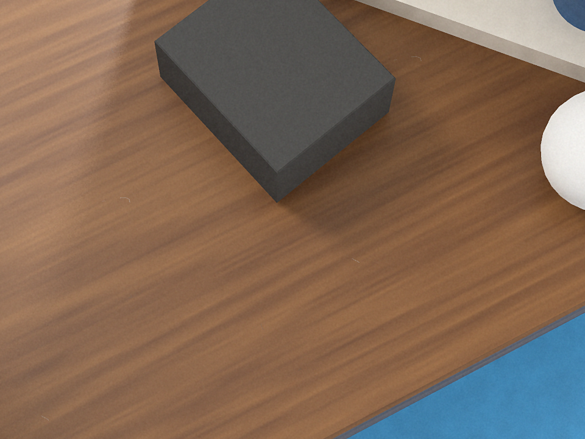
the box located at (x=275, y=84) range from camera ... 717 mm
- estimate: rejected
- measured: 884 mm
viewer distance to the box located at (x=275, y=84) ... 884 mm
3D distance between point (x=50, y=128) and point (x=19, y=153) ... 28 mm
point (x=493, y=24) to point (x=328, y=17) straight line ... 124 mm
